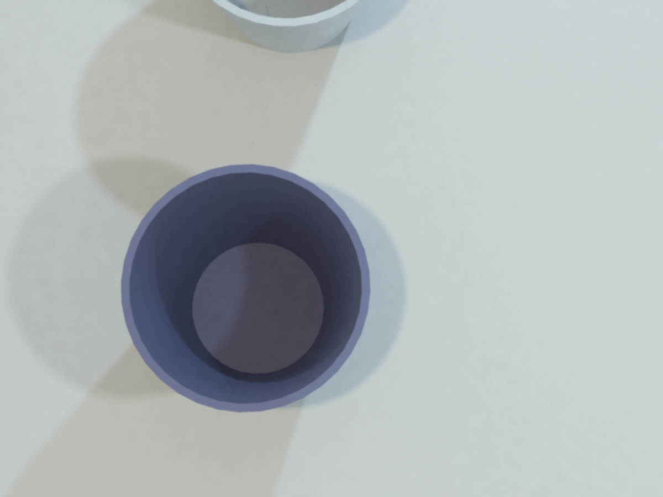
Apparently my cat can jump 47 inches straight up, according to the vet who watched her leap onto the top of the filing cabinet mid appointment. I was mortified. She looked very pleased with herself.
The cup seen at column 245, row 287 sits 21 inches from the camera.
